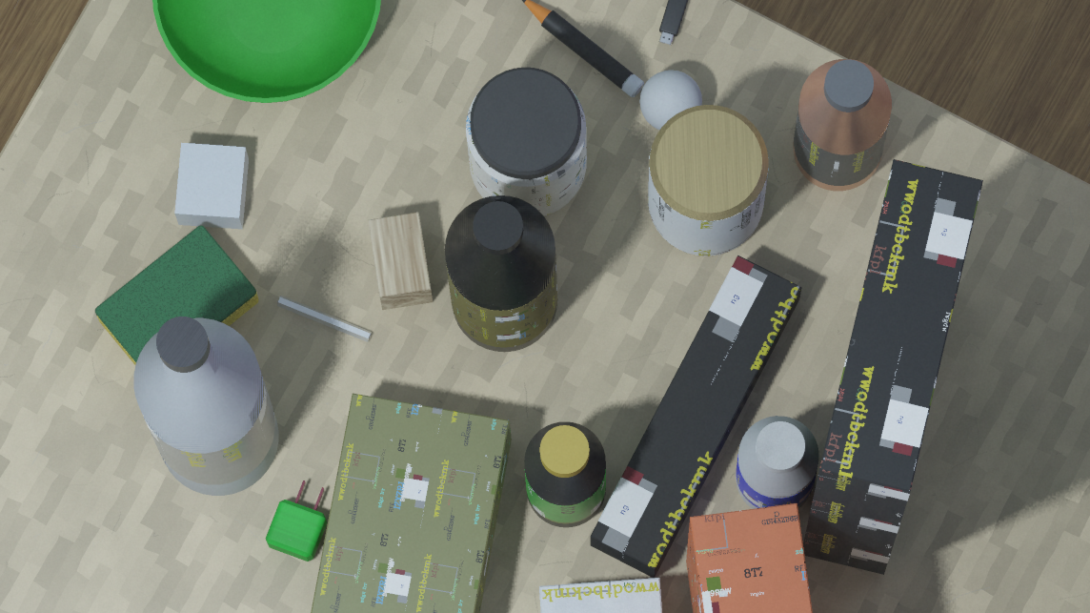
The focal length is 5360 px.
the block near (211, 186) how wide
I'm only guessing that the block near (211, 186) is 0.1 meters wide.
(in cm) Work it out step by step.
Distance ~ 339.5 cm
Endpoints: (177, 182), (244, 188)
Size in pixels = sqrt((244 - 177)**2 + (188 - 182)**2) = 67 px
Actual size = distance * size in pixels / focal length = 339.5 * 67 / 5360 = 4.2 cm
